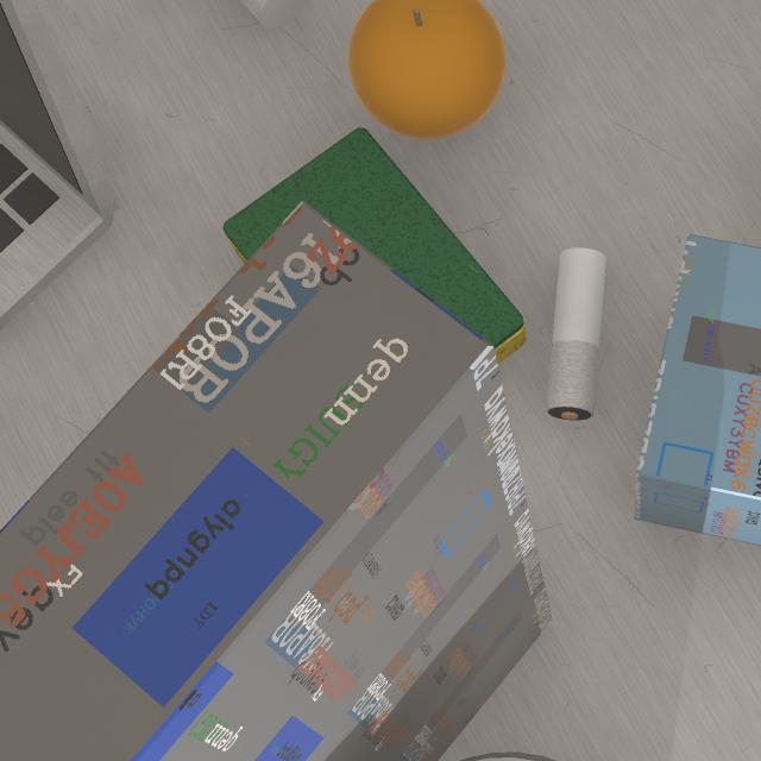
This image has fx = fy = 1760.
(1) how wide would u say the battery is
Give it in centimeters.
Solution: 1.8 centimeters
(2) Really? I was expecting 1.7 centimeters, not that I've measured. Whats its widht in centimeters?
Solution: 1.8 centimeters
